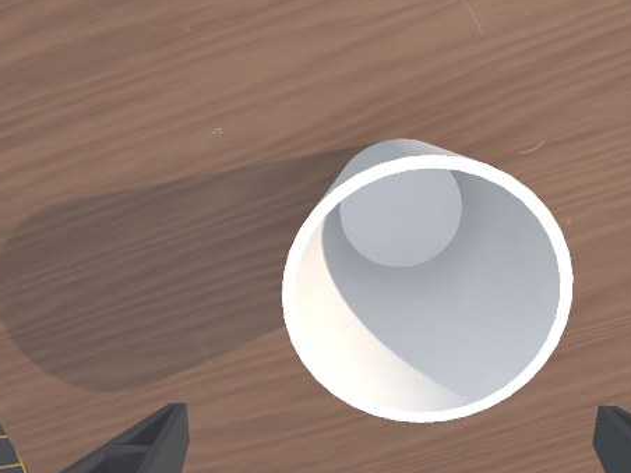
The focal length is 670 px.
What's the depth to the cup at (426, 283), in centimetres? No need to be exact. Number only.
23
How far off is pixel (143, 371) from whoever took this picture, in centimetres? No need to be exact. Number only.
27
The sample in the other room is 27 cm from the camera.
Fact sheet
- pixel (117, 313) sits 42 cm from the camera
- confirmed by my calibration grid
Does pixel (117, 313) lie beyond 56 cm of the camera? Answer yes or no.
no
